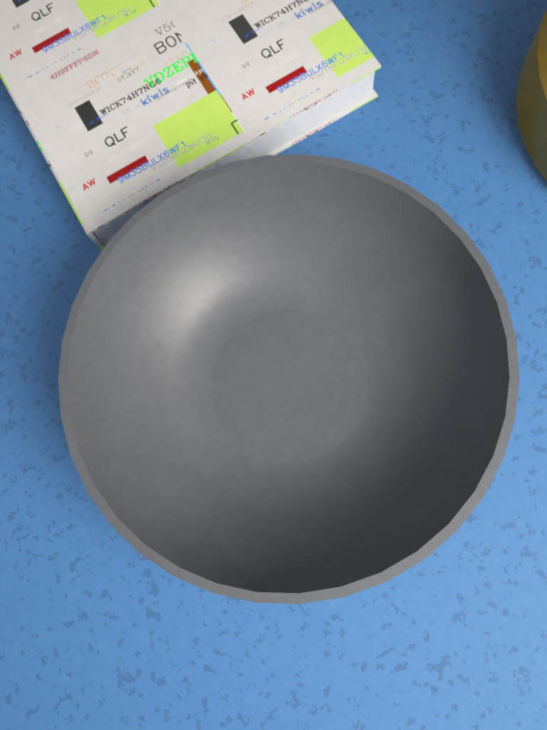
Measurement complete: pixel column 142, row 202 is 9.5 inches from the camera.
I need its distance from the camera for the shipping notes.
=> The stated value is 9.5 inches.
